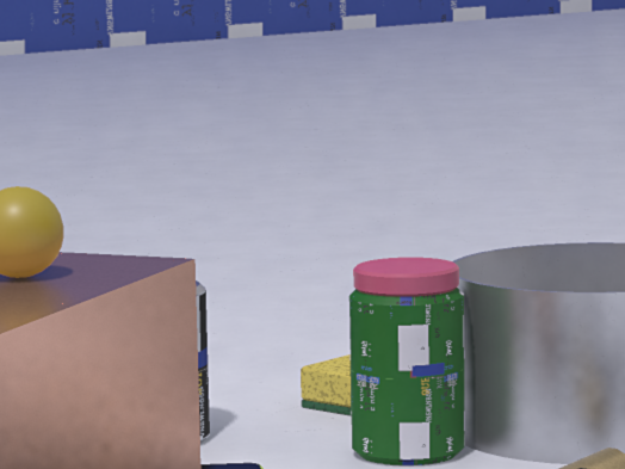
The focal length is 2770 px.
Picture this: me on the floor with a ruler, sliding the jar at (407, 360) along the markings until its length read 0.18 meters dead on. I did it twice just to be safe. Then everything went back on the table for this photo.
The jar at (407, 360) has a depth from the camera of 2.38 meters.
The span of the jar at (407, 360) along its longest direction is 0.18 meters.
